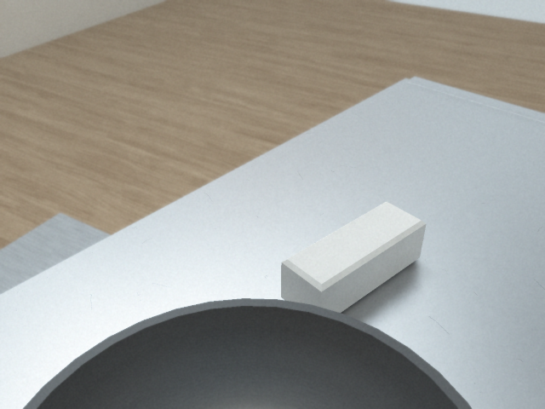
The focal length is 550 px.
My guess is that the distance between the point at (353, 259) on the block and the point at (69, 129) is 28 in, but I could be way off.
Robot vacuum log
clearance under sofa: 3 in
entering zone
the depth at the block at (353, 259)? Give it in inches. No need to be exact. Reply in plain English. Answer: The distance between the lens and the block at (353, 259) is 7 in.
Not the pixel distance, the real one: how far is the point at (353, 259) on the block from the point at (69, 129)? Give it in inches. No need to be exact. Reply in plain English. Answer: The Euclidean distance from the point at (353, 259) on the block to the point at (69, 129) measures 107 in.
